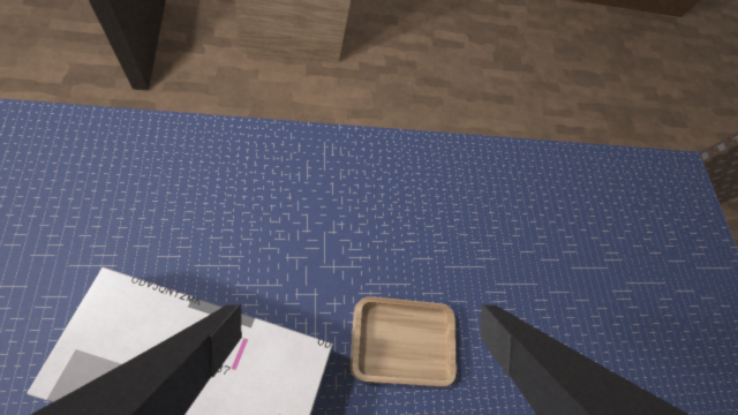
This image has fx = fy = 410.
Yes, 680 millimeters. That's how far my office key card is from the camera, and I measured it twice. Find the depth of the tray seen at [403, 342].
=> ~365 millimeters
